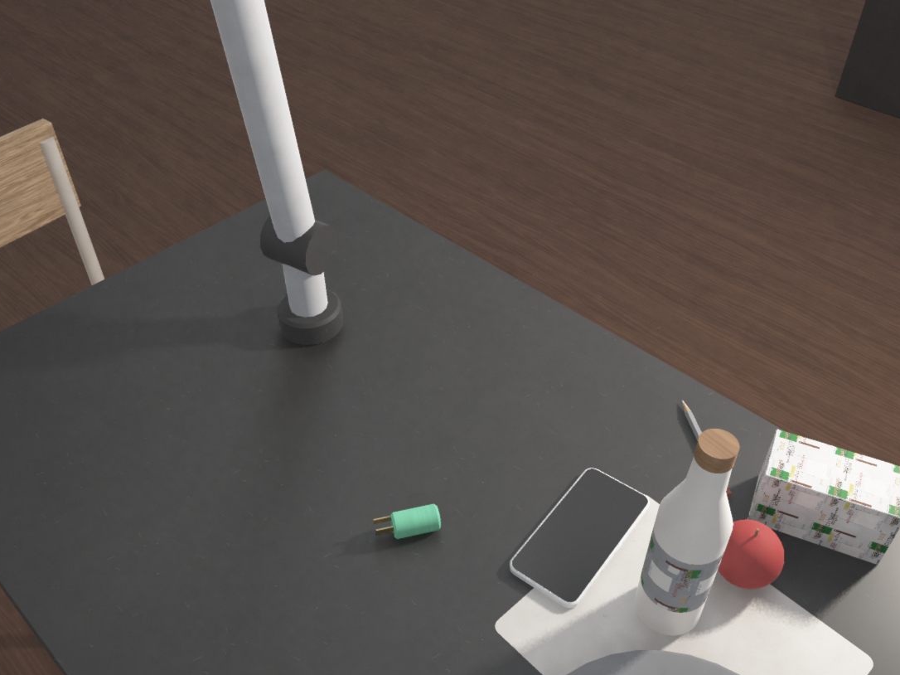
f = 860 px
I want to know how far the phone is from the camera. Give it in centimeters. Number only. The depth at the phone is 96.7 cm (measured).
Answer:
96.7
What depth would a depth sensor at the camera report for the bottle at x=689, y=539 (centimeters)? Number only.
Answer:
78
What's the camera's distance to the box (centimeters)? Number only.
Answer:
91.2
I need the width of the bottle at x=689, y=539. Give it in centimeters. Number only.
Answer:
6.6
